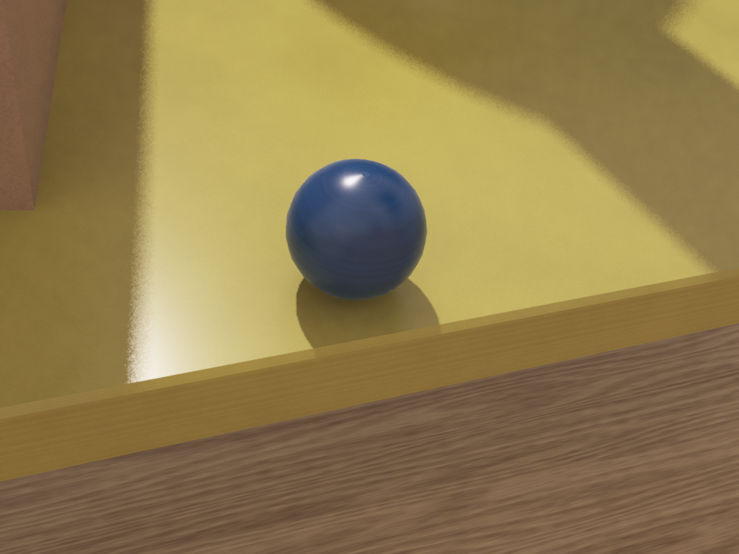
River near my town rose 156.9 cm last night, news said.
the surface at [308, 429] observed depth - 137.7 cm
